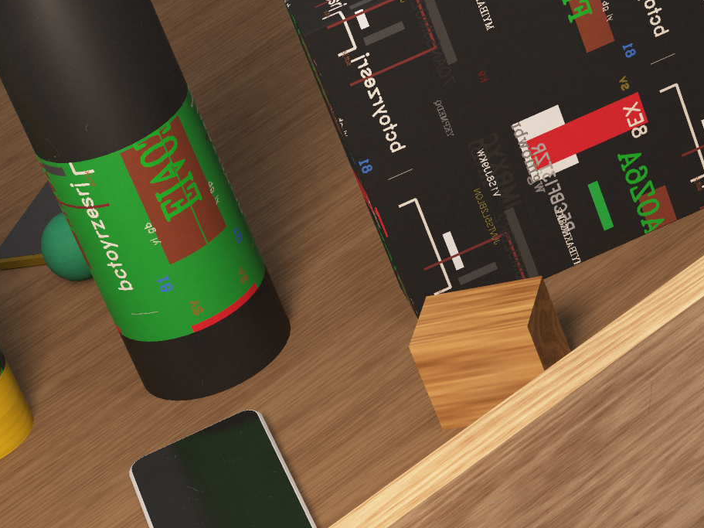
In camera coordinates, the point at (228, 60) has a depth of 6.3 feet.
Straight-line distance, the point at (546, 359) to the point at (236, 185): 1.3 feet.
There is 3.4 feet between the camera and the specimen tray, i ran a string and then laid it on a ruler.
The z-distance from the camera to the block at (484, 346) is 4.7 feet.
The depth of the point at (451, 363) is 4.7 feet.
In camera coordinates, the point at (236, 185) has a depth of 5.8 feet.
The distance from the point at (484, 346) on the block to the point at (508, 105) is 0.5 feet.
